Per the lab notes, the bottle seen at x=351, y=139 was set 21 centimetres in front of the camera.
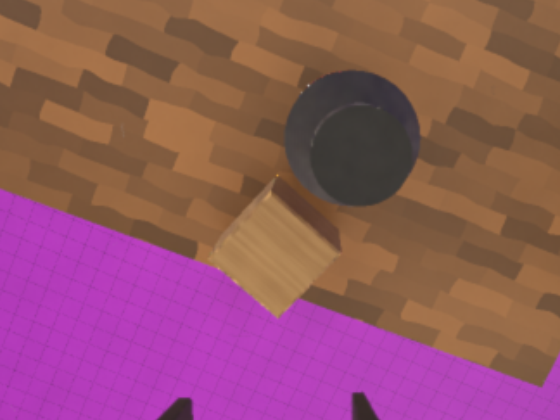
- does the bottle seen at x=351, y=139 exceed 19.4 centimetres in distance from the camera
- yes
